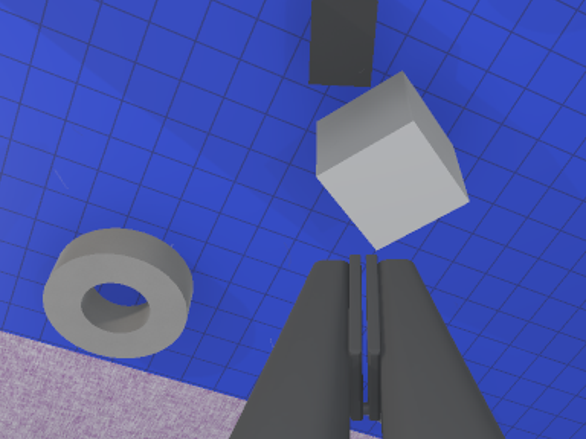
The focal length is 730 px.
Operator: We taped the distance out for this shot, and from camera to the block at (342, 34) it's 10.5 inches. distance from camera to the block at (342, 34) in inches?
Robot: 10.5 inches.
